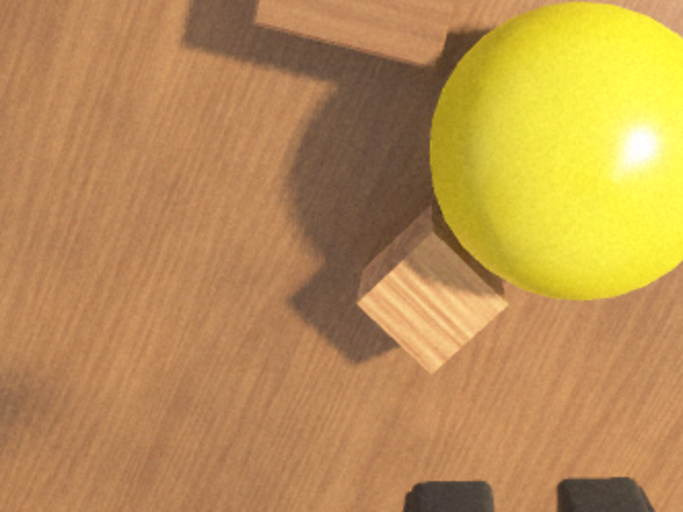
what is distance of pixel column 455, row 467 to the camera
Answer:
About 11.5 in
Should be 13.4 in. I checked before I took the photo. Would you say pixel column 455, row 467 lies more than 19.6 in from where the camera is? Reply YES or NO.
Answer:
NO
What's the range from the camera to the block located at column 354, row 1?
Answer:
About 10.2 in
